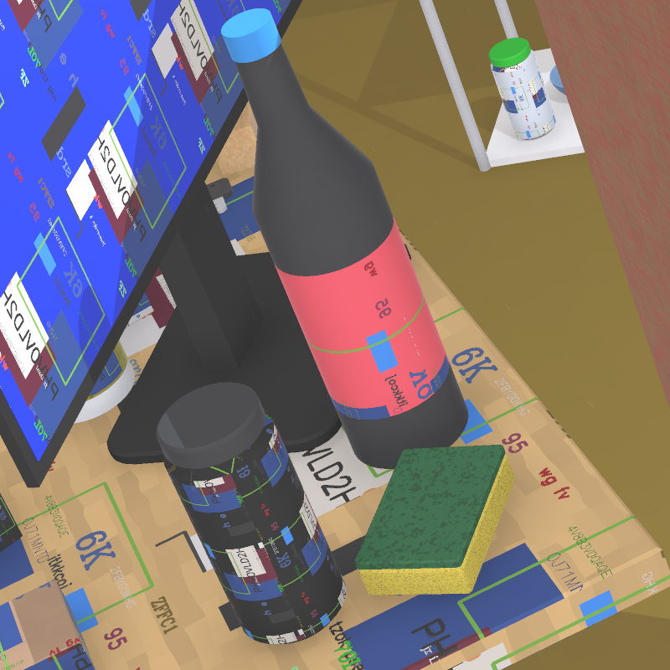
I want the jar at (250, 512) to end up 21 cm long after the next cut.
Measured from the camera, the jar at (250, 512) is 135 cm away.
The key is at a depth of 185 cm.
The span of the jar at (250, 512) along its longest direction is 16 cm.
